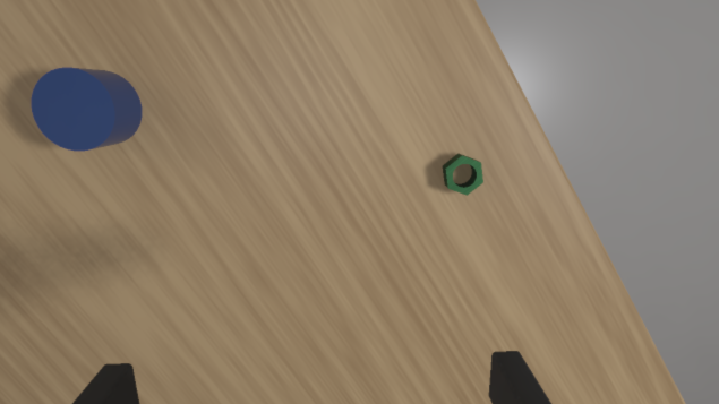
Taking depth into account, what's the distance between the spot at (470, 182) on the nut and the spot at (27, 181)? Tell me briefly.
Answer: Approximately 245 mm.
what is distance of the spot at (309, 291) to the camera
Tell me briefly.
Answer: 265 mm.
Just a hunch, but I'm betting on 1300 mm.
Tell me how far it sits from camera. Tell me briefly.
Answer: 265 mm.
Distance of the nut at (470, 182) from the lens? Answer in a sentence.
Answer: That's 244 mm.
